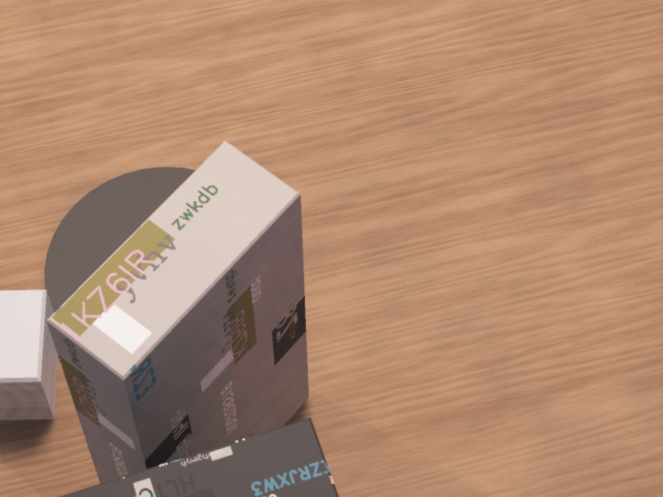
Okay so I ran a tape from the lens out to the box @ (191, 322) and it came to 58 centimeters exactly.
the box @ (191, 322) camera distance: 58 centimeters
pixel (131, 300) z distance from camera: 57 centimeters
